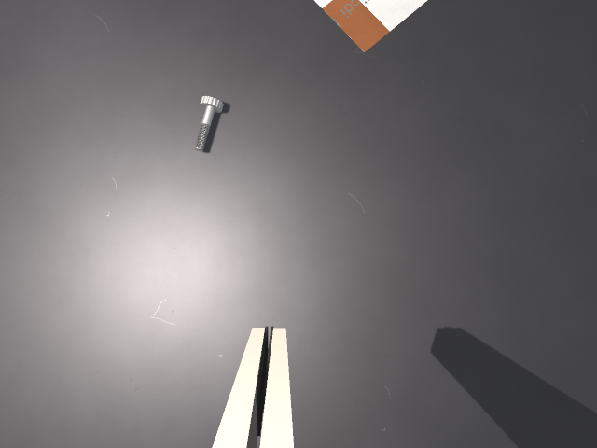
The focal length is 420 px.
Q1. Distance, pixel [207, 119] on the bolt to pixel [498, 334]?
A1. 22.3cm

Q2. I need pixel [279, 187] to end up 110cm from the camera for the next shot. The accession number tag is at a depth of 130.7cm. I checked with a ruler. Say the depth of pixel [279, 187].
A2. 27cm

